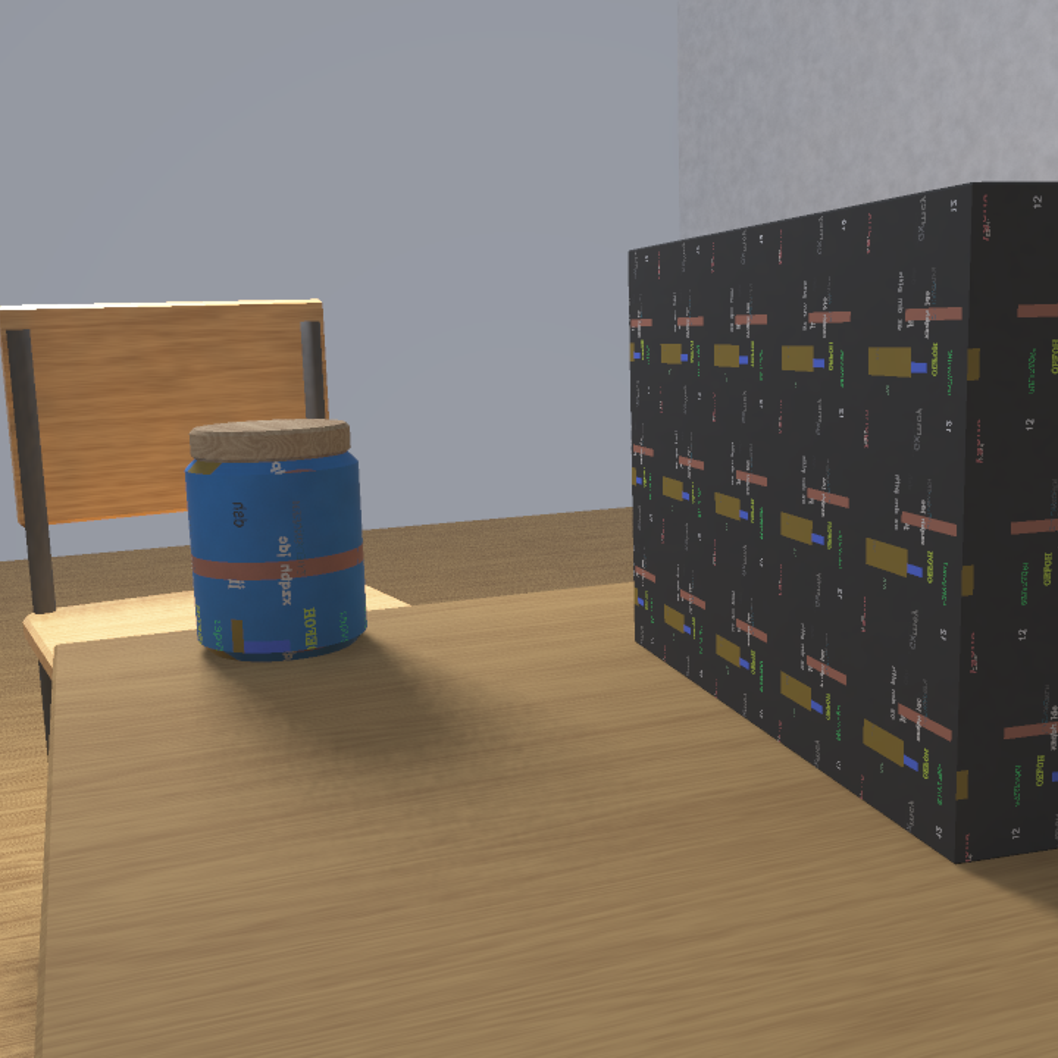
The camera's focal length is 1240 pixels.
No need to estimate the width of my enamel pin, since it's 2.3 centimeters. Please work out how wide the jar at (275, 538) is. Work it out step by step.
Depth ~ 60.9 cm
Opposite edges: (192, 545), (362, 535)
Apparent size = sqrt((362 - 192)**2 + (545 - 535)**2) = 170 px
Real size = depth * apparent size / focal length = 60.9 * 170 / 1240 = 8.3 cm
